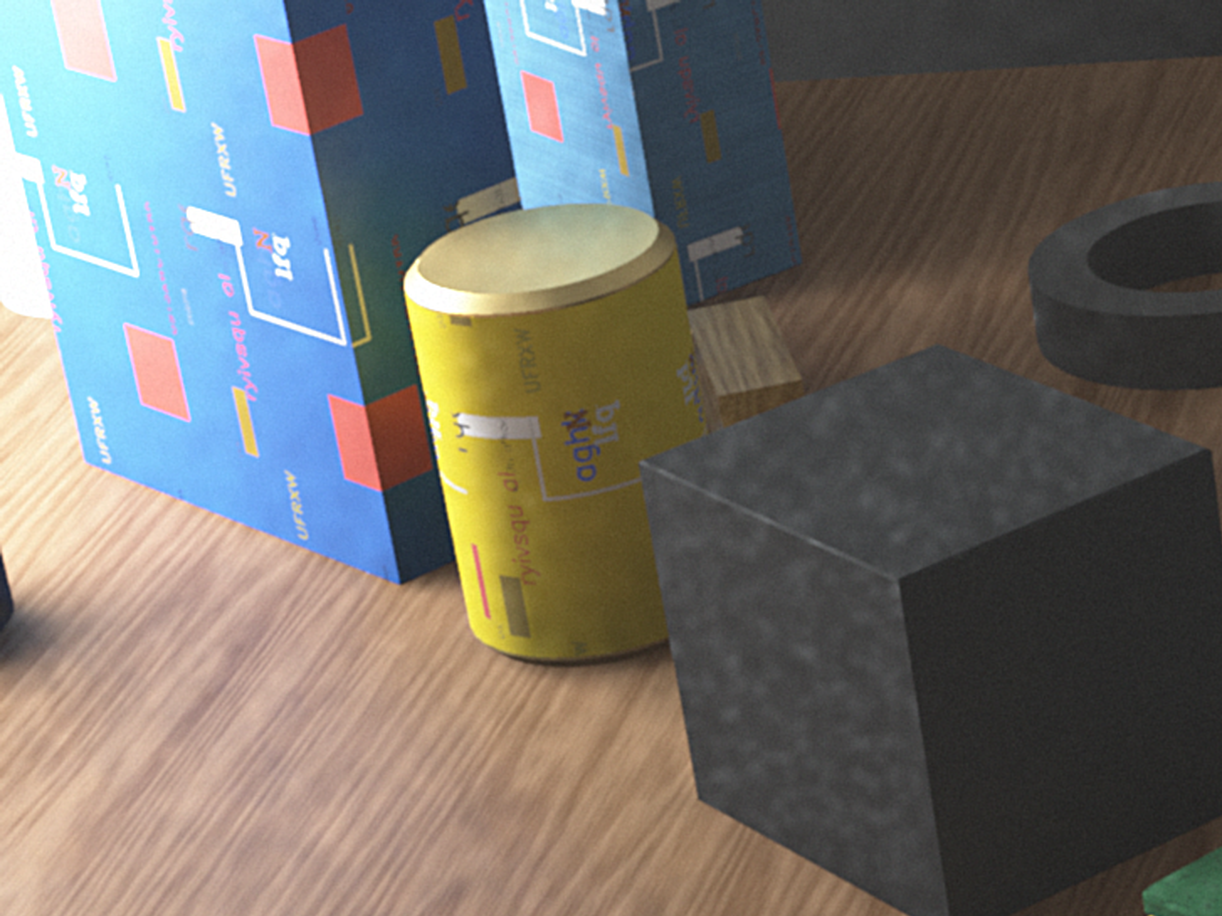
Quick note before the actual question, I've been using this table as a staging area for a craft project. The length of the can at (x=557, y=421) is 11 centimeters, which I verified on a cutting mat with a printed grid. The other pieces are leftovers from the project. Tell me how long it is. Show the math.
Actual span = 11.0 cm (from the question)
Answer: 11.0 cm
